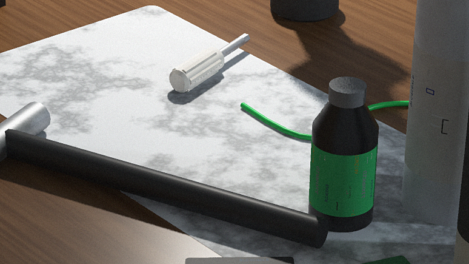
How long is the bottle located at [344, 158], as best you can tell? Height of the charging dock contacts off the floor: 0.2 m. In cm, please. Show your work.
Depth ≈ 130.6 cm
Opposite edges: (339, 232), (348, 76)
Span in pixels = sqrt((348 - 339)^2 + (232 - 76)^2) = 156 px
Focal length ≈ 1620 px
True span = depth * span in pixels / focal length = 130.6 * 156 / 1620 = 12.6 cm
